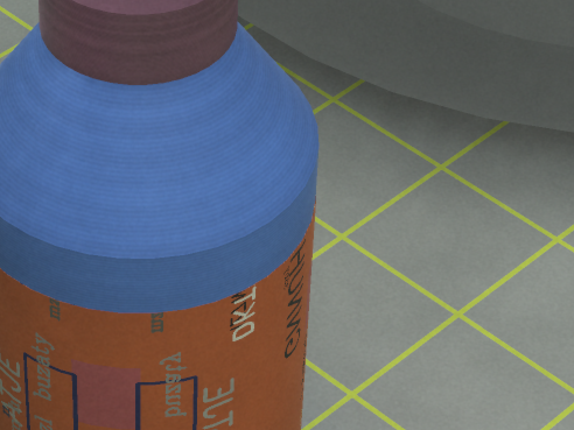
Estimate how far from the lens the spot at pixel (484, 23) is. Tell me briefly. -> I'd say 51 centimeters.
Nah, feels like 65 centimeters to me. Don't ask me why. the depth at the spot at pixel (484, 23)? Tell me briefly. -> 51 centimeters or so.
